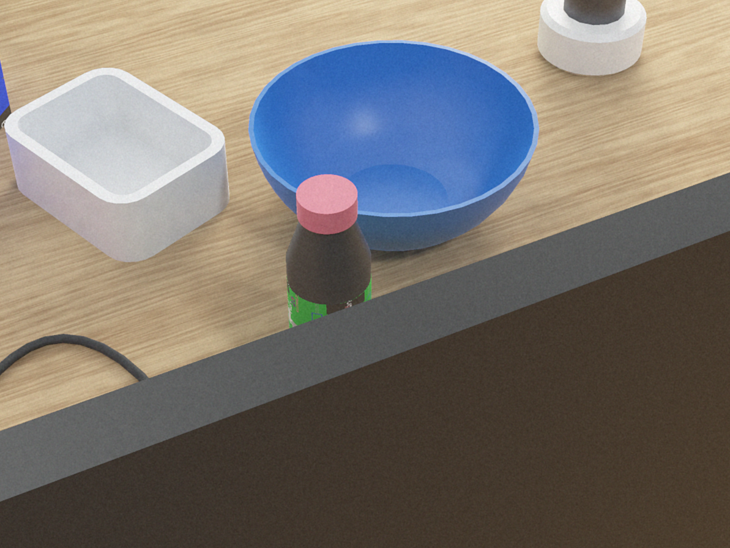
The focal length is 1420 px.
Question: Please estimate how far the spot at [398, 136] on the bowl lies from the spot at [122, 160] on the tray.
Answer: Somewhere around 18.1 cm.

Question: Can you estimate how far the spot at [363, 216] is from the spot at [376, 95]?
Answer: Roughly 15.9 cm.

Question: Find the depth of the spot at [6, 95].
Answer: Somewhere near 95.2 cm.

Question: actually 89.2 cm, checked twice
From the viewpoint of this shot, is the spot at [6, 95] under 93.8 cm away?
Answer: Yes

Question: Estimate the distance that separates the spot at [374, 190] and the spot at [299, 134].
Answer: I get 5.6 cm.

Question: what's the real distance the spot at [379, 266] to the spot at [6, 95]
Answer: It comes to 27.2 cm.

